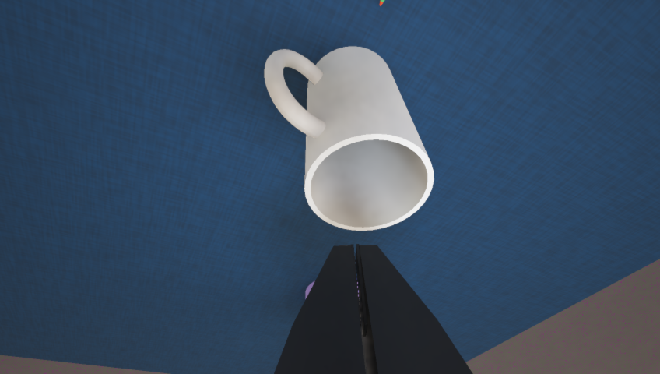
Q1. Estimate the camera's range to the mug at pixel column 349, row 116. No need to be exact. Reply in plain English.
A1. I'd estimate 16 cm.

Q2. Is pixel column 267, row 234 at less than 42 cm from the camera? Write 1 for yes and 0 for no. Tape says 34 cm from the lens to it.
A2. 1

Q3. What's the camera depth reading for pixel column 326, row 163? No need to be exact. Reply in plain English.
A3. 20 cm from the camera.

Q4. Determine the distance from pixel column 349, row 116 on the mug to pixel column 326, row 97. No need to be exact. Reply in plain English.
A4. Straight line: 3 cm.

